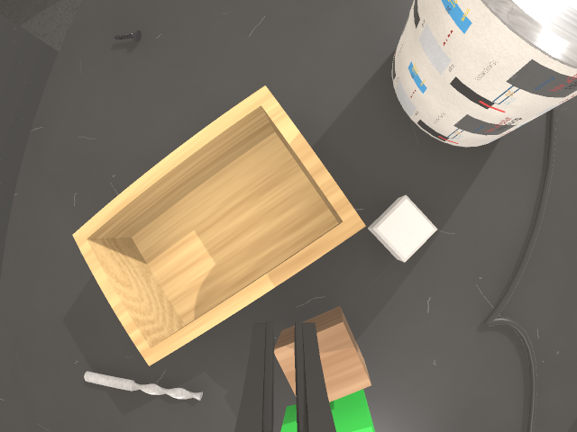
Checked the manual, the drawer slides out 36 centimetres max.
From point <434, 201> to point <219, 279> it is 11.5 centimetres.
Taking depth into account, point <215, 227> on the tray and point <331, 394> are 9.8 centimetres apart.
